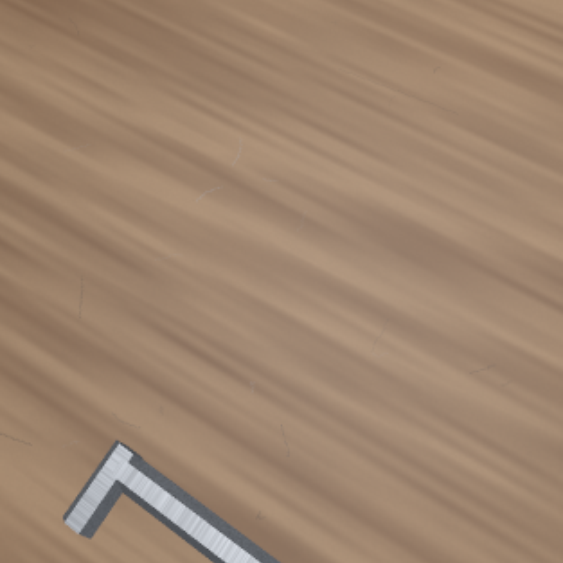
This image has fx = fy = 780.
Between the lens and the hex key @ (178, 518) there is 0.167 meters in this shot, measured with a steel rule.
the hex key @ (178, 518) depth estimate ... 0.167 meters.
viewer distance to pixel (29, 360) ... 0.186 meters.
